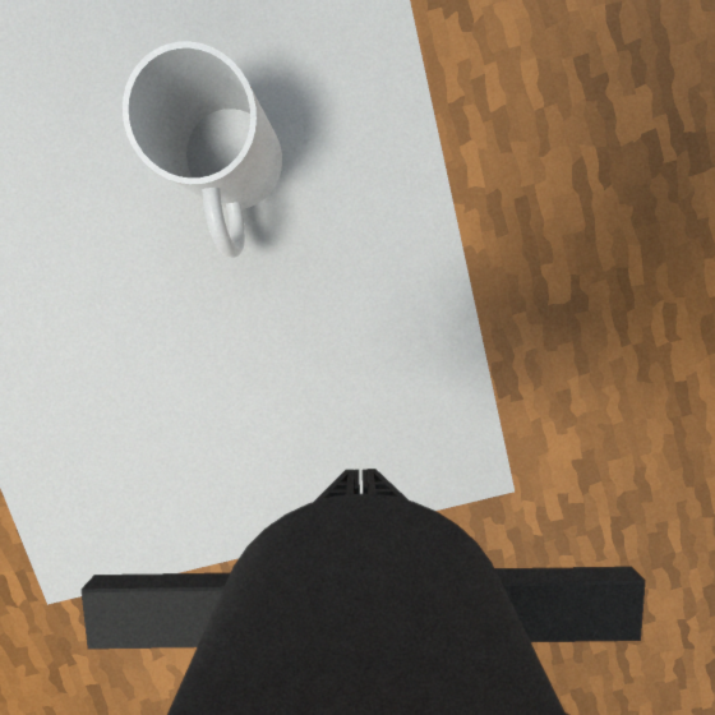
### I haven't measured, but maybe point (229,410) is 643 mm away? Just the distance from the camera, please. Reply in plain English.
It's roughly 359 mm from the lens.

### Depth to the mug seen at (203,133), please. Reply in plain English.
Its depth is about 323 mm.

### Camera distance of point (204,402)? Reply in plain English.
358 mm from the camera.

